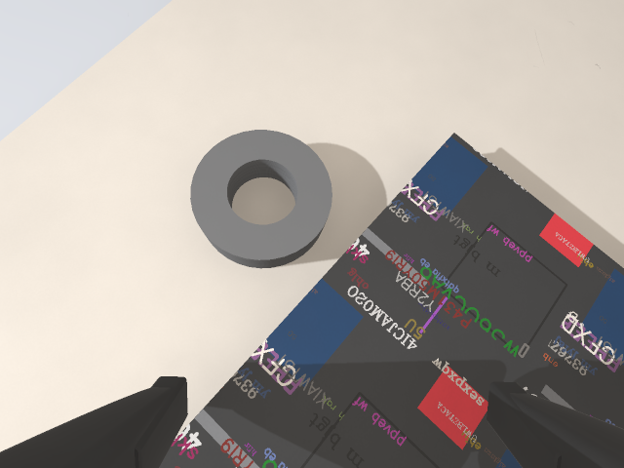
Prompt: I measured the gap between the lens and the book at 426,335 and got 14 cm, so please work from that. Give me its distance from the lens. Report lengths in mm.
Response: 140 mm

